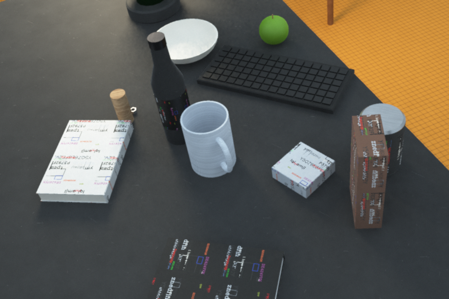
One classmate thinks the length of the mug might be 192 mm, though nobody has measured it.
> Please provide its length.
137 mm
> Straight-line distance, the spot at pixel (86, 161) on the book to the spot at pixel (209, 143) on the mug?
255 mm
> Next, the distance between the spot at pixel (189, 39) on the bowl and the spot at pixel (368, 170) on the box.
658 mm
